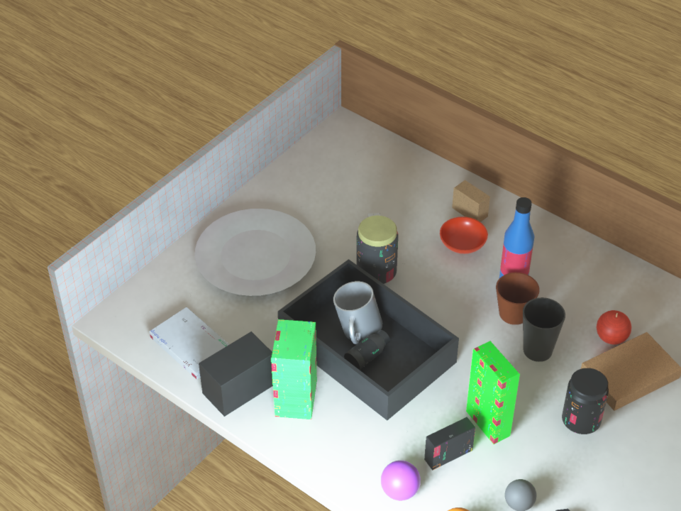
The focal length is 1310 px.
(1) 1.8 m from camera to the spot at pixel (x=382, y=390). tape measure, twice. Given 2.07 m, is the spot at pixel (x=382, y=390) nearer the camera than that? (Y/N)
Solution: Y
